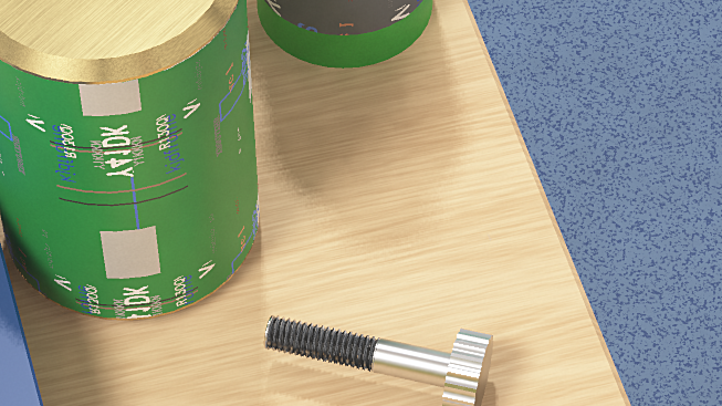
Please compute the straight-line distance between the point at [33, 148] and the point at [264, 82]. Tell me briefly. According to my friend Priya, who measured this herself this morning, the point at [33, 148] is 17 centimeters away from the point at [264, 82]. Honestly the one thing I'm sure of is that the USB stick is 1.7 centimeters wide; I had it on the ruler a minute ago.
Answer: 17 centimeters
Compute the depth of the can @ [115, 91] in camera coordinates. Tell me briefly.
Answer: 84.7 centimeters from the camera.
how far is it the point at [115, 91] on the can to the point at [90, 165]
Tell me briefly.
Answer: It comes to 4.1 centimeters.
